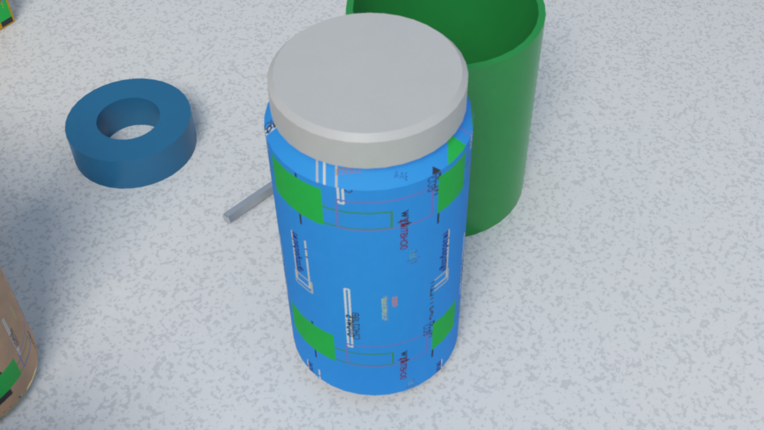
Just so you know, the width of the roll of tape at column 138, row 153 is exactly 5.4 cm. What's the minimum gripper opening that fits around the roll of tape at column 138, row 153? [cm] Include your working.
Real size = 5.4 cm (from the question)
There's nothing to calculate: the width is 5.4 cm.
